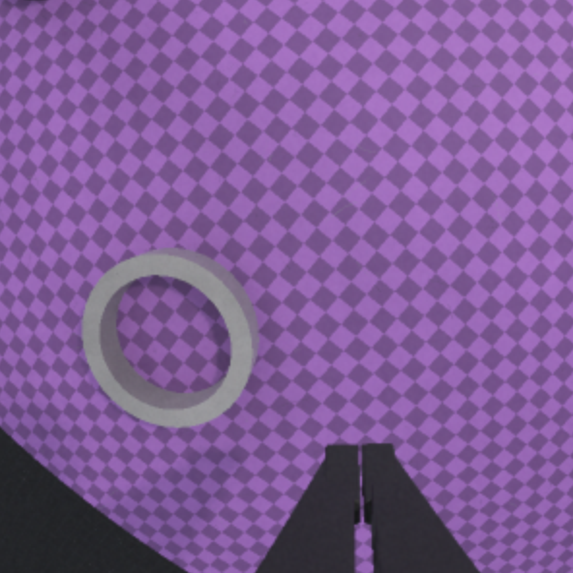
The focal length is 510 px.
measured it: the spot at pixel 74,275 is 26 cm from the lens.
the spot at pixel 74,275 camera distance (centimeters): 26
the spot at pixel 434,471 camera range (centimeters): 26.3
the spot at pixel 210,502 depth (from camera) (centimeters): 28
